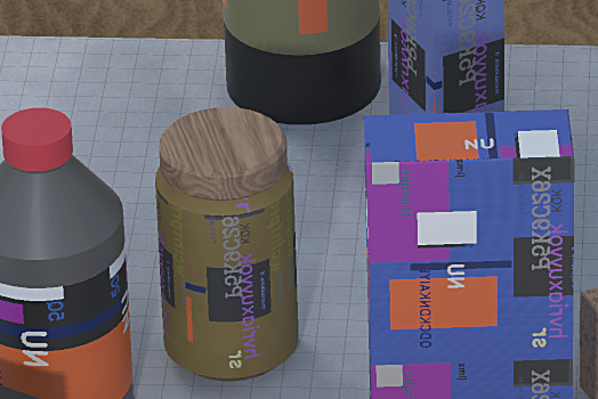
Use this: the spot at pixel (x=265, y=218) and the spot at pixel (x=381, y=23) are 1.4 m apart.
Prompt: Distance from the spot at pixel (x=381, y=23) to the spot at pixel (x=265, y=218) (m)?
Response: 1.4 m

